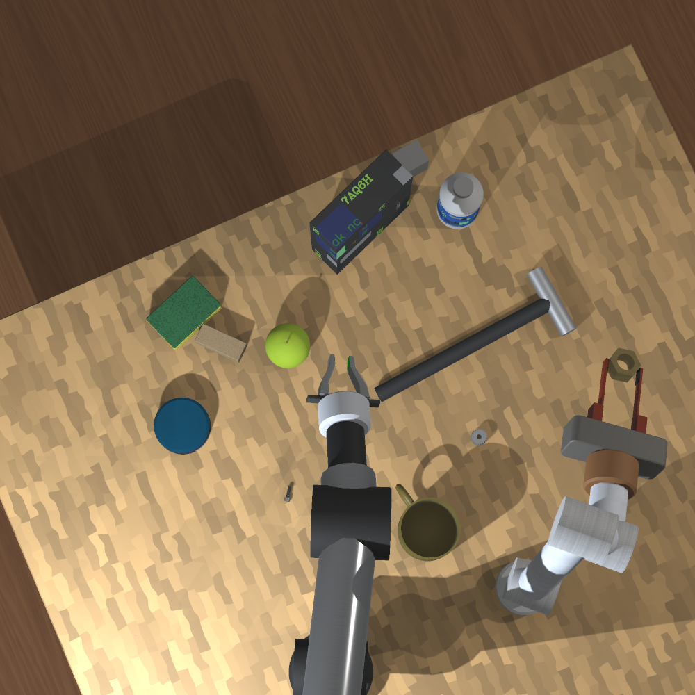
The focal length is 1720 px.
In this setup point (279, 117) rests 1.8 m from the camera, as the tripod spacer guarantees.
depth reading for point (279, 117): 1.8 m
